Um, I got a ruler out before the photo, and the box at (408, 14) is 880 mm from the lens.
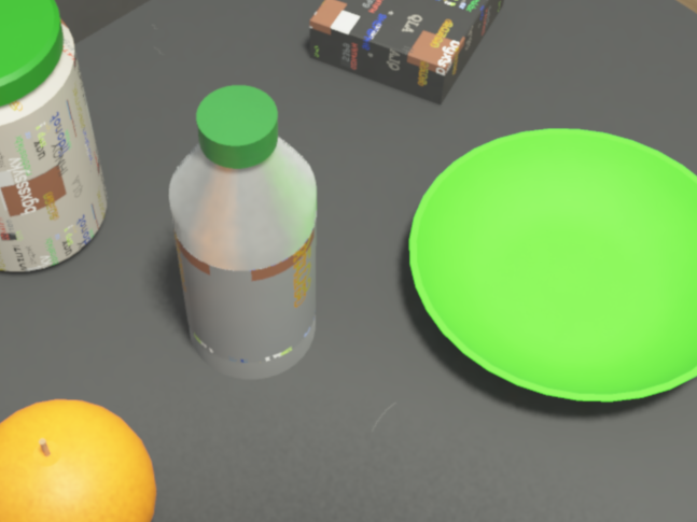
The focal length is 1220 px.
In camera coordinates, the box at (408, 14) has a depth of 880 mm.
